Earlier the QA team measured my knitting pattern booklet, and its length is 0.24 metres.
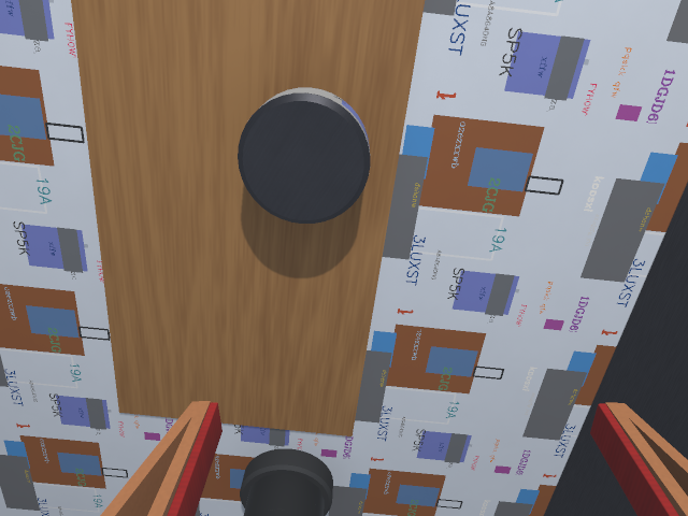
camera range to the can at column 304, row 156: 0.306 metres
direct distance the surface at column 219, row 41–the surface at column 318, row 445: 0.358 metres
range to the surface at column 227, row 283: 0.388 metres
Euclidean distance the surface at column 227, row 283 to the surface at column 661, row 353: 1.369 metres
